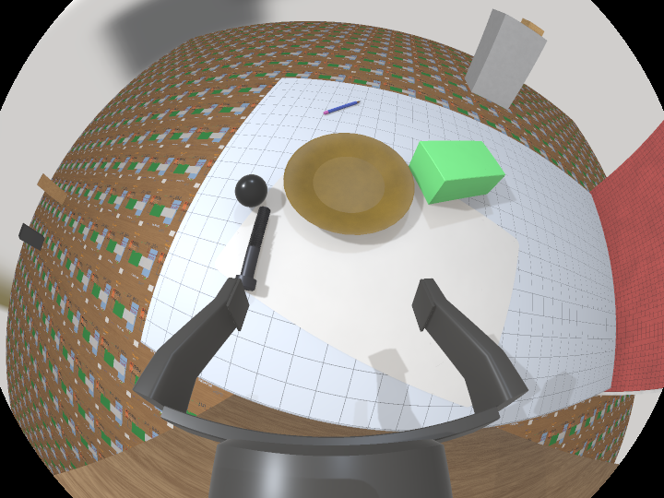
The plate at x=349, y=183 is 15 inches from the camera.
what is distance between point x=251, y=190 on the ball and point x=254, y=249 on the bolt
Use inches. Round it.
4
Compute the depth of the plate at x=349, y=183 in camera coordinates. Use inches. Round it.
15
